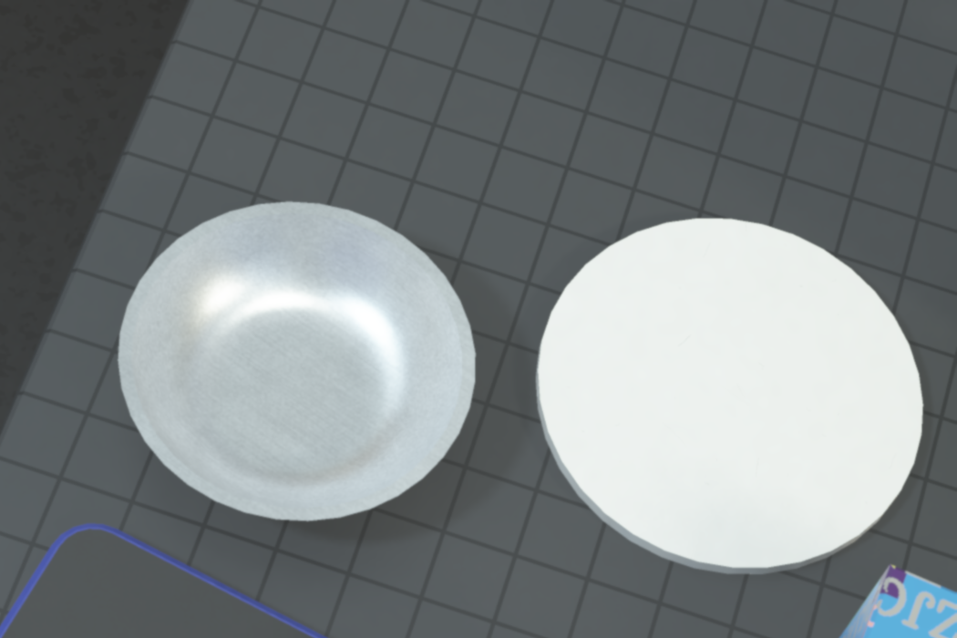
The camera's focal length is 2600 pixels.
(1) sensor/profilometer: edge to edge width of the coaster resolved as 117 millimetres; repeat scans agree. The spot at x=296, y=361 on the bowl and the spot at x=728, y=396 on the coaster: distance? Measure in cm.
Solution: 13.1 cm
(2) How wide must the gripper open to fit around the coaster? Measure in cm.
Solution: 11.7 cm
